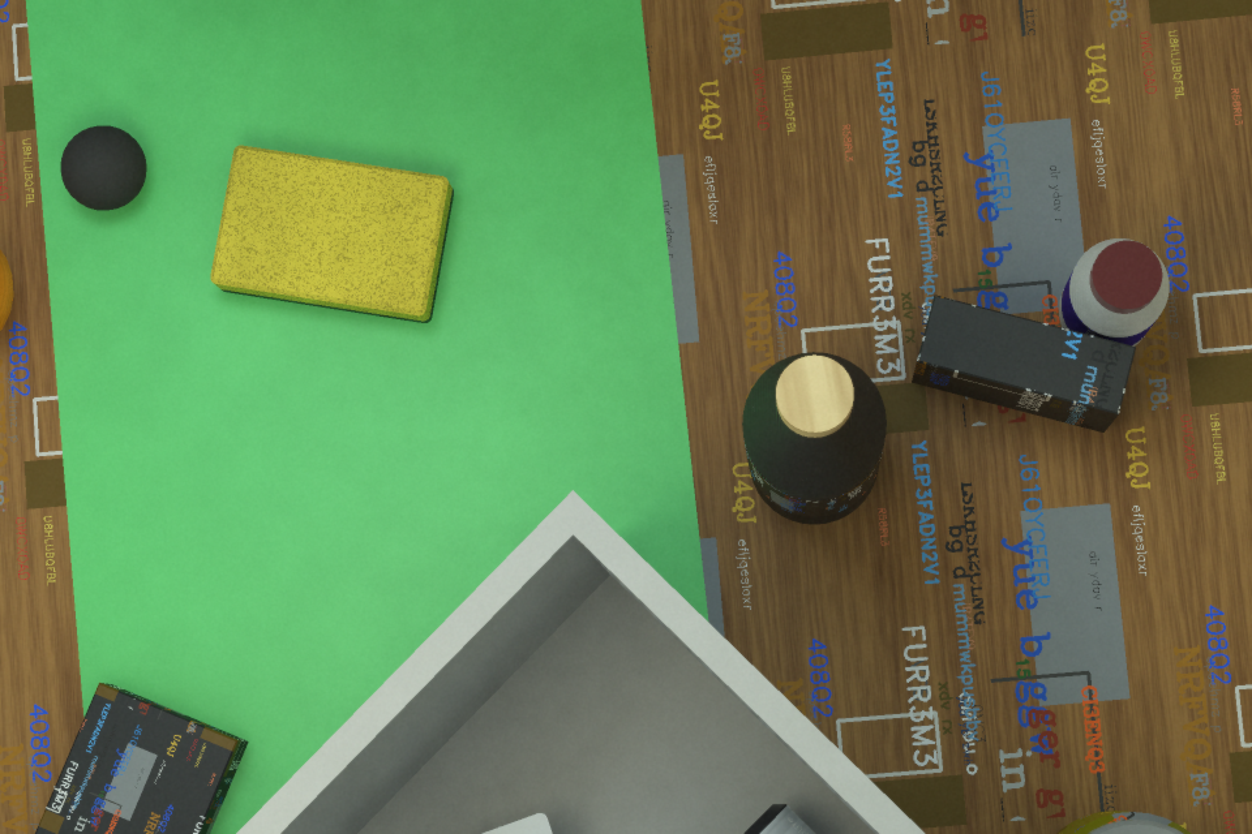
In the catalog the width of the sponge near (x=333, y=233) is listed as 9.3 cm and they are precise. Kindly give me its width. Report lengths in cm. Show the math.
True size: about 9.3 cm (given)
So the width is 9.3 cm.
